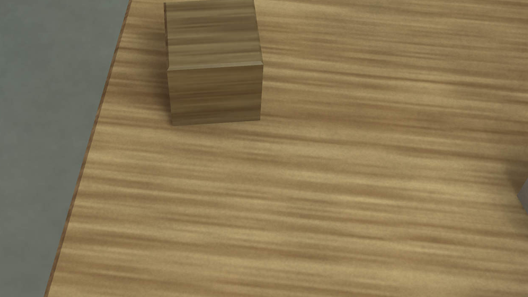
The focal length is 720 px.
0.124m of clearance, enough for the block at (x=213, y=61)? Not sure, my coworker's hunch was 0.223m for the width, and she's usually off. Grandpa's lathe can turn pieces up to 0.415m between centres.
yes
